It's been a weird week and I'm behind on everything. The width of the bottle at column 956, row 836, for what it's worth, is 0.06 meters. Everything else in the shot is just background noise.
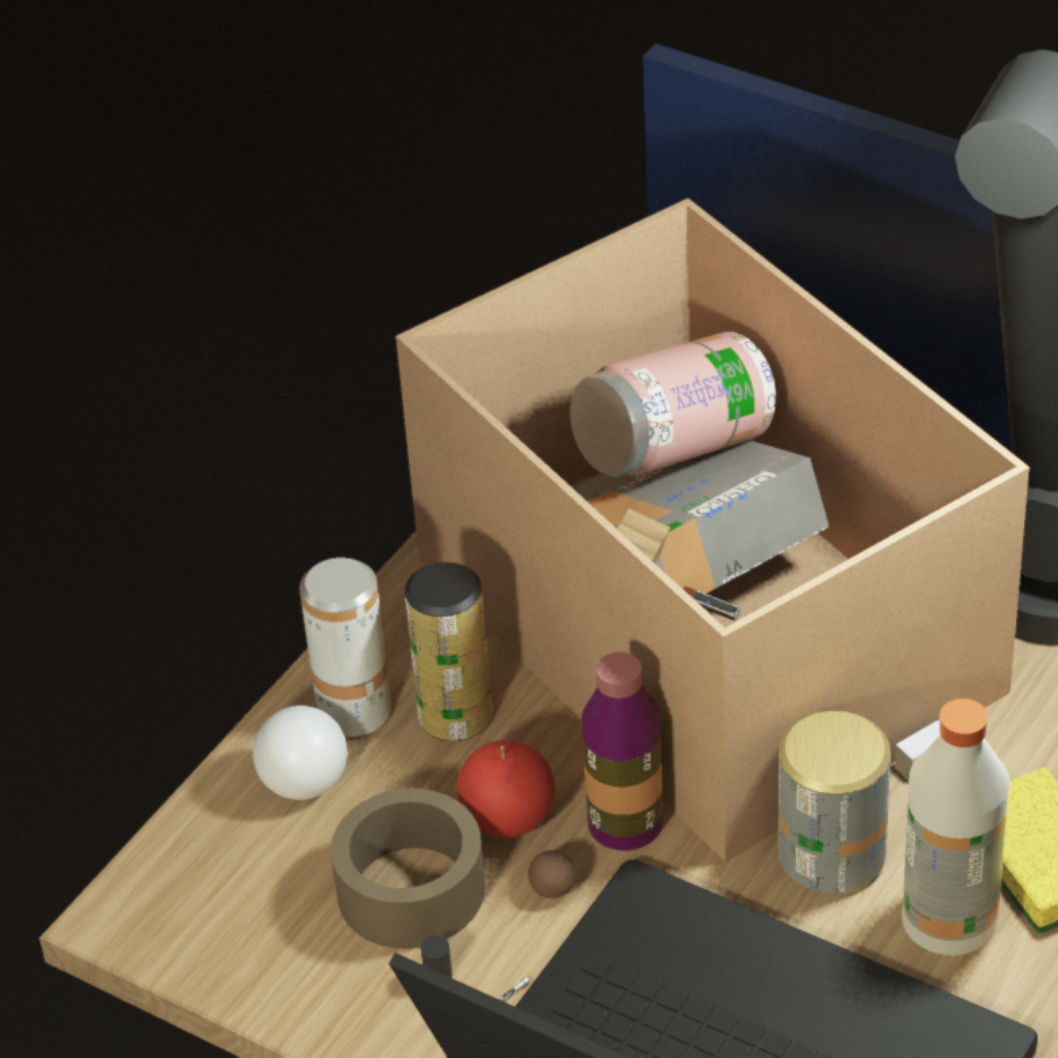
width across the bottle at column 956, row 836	0.06 meters
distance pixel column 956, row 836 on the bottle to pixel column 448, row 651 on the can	0.38 meters
